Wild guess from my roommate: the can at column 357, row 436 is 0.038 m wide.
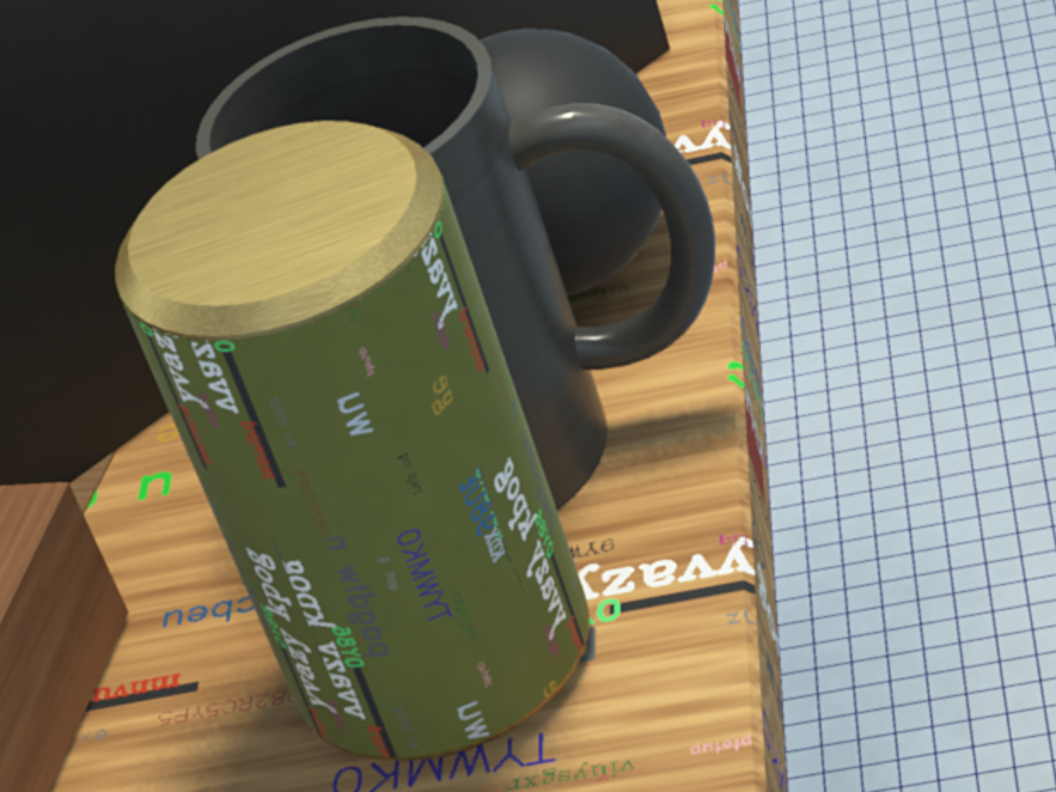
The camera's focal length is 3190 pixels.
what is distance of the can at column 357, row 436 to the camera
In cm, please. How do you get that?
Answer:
True span ~ 6.4 cm
Opposite edges: (210, 502), (513, 381)
Span in the image = sqrt((513 - 210)**2 + (502 - 381)**2) = 326 px
Depth = focal length * true span / span in the image = 3190 * 6.4 / 326 = 62.6 cm
